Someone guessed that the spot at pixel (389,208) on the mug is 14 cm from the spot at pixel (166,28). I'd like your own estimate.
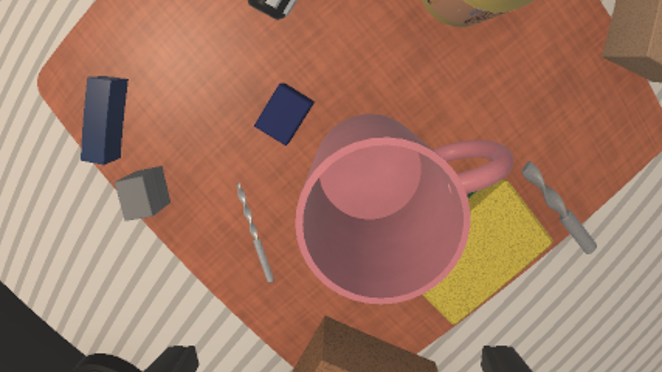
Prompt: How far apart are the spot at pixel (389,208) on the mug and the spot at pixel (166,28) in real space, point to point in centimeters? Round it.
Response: 19 cm

